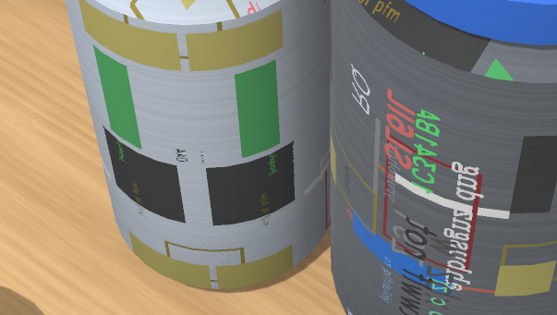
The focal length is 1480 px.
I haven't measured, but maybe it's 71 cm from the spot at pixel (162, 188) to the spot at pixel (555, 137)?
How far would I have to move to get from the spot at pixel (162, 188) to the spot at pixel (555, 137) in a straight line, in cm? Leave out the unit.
10.9
